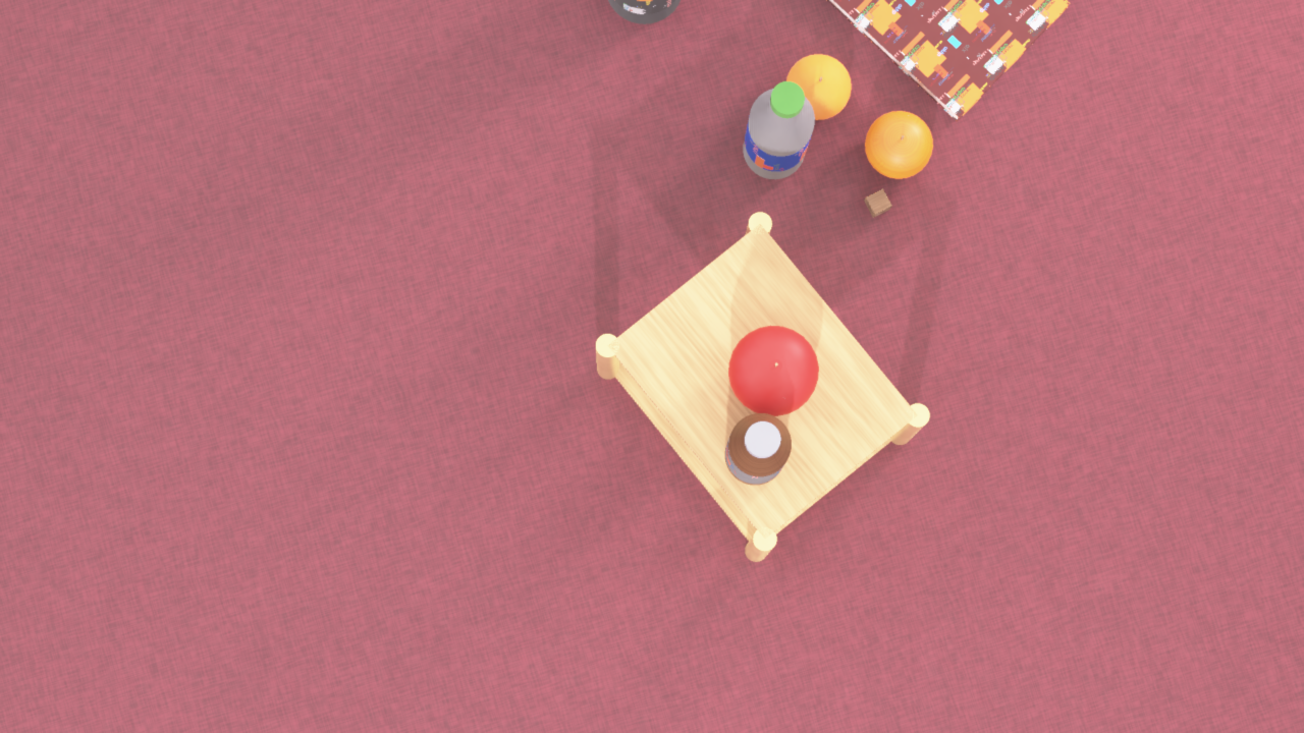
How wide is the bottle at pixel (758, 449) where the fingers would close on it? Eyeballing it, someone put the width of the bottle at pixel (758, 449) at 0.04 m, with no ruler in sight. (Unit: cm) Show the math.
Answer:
Distance from the camera: about 253.3 cm
Endpoints: (730, 435), (785, 462)
Size in the image = sqrt((785 - 730)^2 + (462 - 435)^2) = 61 px
Focal length: about 2970 px
Actual size = distance from the camera * size in the image / focal length = 253.3 * 61 / 2970 = 5.2 cm
